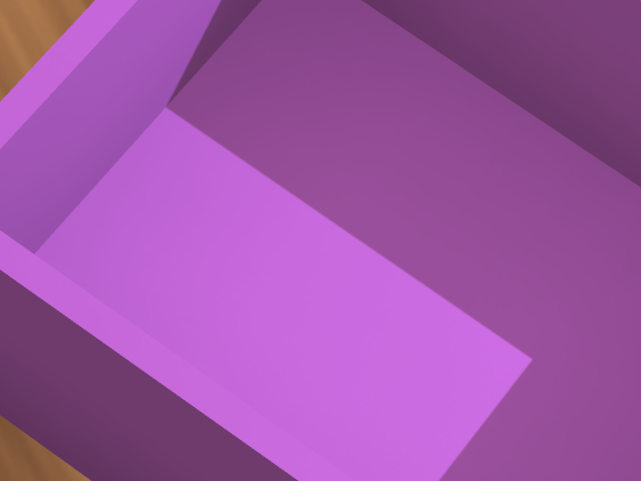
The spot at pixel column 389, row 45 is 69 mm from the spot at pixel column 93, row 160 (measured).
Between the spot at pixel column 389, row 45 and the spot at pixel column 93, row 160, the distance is 69 mm.
